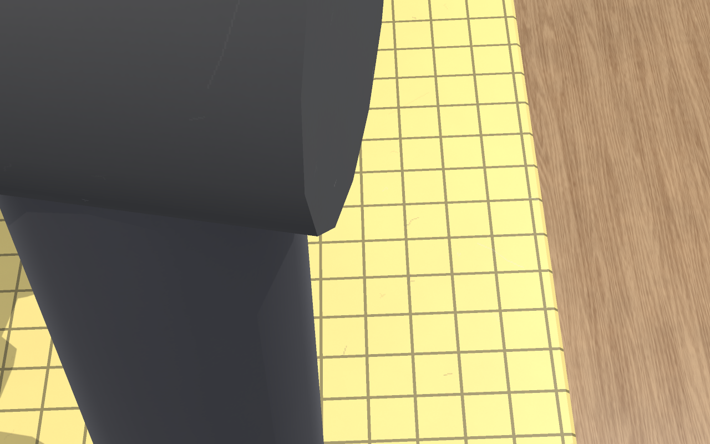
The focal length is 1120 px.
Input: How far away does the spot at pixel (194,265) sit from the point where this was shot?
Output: 21.6 centimetres
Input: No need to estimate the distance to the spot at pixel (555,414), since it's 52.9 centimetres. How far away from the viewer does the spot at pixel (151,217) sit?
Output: 20.1 centimetres
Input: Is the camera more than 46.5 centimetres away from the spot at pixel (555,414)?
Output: Yes
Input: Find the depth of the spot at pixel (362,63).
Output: 21.1 centimetres
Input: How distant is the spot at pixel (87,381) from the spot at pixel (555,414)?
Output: 32.3 centimetres
